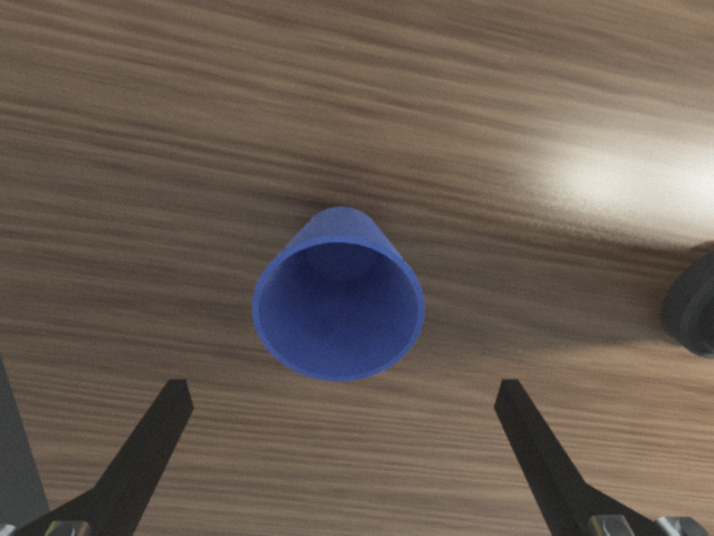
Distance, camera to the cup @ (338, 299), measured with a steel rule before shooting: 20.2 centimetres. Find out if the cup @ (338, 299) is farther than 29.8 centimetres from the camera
No.
